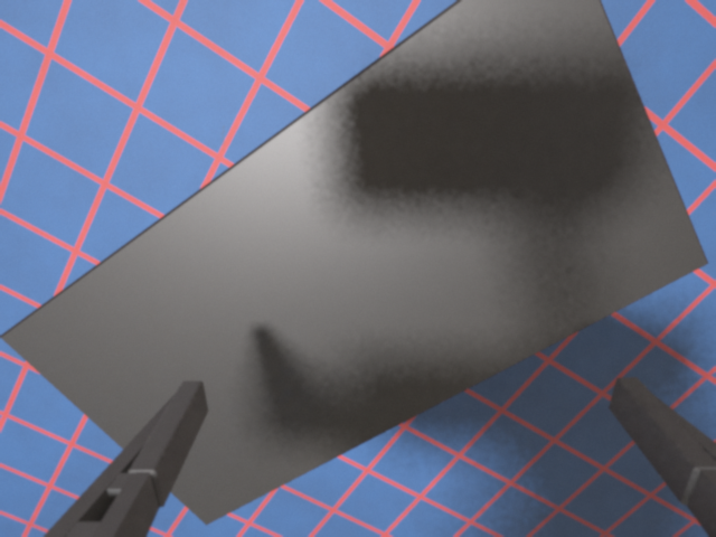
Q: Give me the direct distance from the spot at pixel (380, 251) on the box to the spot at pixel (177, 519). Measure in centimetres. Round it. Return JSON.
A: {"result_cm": 22}
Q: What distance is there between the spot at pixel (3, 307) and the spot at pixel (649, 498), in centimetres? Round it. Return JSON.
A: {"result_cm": 35}
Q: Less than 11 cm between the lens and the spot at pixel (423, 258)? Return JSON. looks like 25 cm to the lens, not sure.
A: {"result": false}
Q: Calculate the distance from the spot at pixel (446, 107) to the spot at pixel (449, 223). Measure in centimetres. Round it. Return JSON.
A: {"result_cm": 3}
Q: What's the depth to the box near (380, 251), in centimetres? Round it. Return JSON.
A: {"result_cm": 13}
